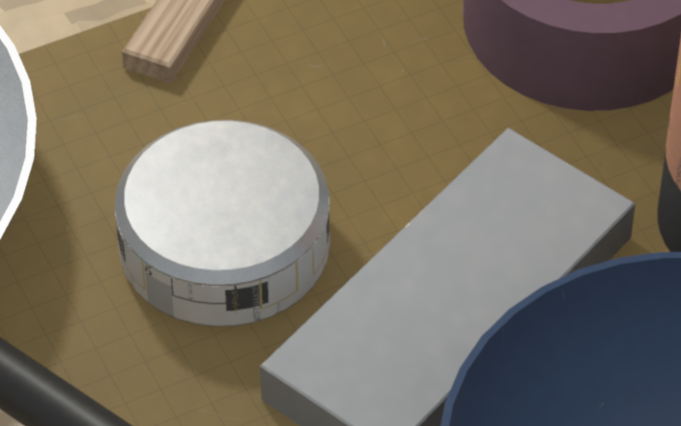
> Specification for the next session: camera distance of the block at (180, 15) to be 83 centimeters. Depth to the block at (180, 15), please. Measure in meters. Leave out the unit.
1.143
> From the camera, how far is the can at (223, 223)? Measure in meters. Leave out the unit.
1.04
